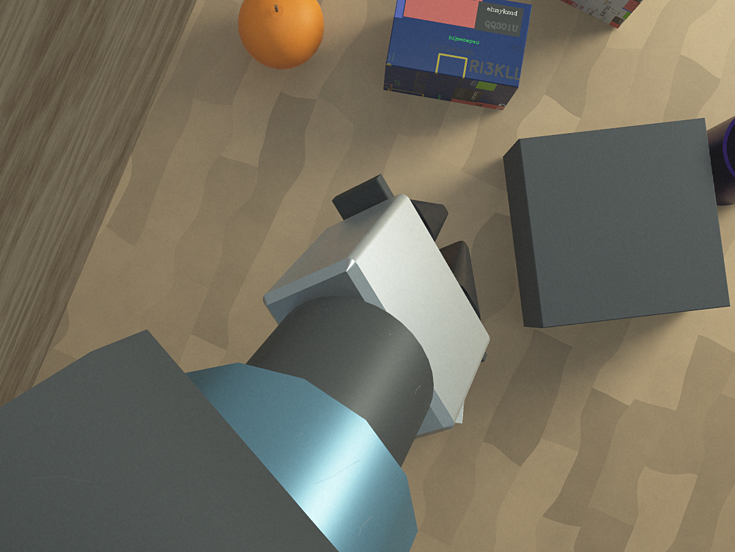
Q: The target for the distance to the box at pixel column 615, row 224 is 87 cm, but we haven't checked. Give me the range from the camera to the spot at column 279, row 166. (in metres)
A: 0.721
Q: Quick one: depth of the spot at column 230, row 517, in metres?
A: 0.153
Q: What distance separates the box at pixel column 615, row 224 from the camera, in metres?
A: 0.645
